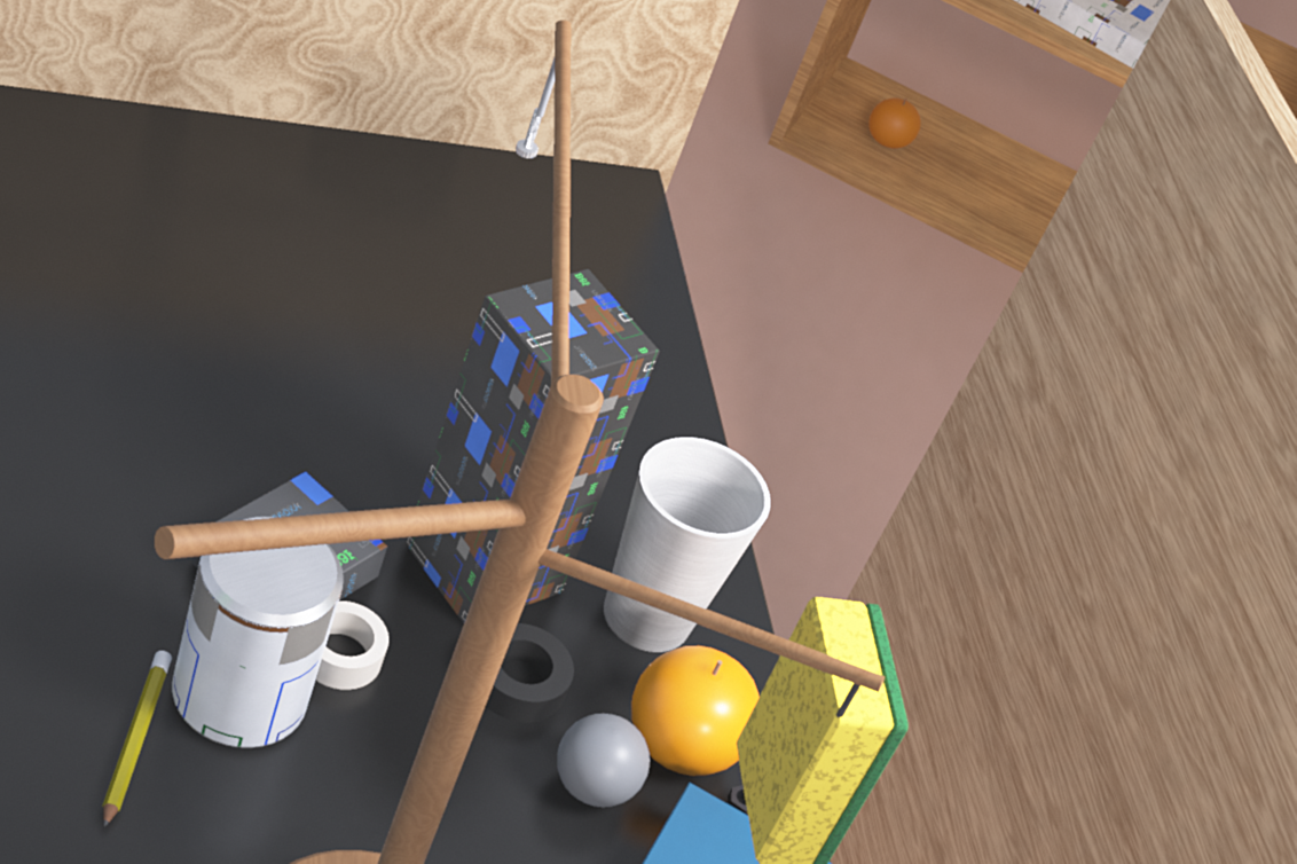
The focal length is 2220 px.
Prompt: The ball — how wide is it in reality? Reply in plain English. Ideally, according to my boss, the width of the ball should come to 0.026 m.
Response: Width-wise, the ball comes in at 0.049 m.

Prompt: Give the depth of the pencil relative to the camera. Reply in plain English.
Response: Measured from the camera, the pencil is 1.166 m away.

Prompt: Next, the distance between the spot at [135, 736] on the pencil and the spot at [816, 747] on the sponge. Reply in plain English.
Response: Straight-line distance, the spot at [135, 736] on the pencil to the spot at [816, 747] on the sponge: 0.427 m.

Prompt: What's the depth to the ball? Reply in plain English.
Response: The distance from the camera to the ball is 1.184 m.

